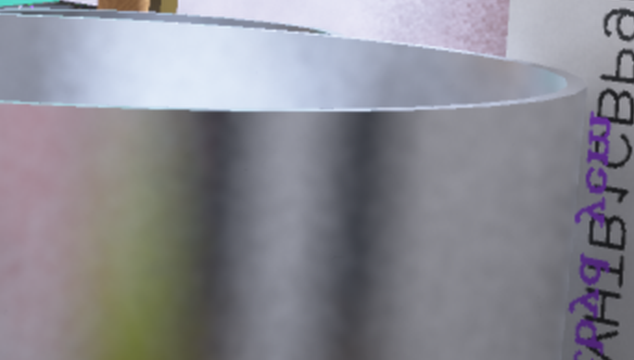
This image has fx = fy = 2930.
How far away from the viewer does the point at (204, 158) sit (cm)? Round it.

39

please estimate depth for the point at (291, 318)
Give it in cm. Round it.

40

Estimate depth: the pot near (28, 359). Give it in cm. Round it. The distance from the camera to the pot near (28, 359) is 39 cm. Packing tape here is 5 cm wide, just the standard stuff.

39

